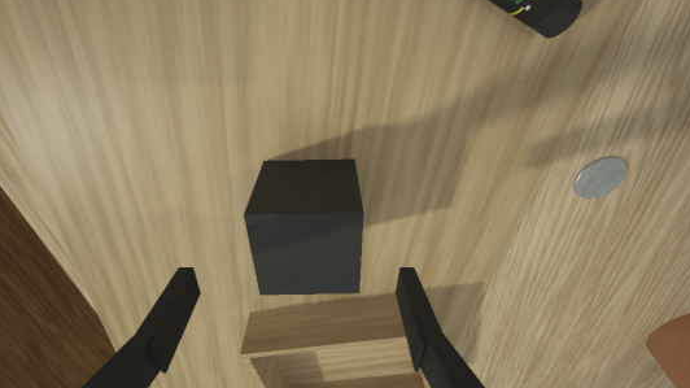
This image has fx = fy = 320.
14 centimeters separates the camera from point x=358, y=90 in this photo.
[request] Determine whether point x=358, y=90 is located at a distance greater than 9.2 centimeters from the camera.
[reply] Yes.
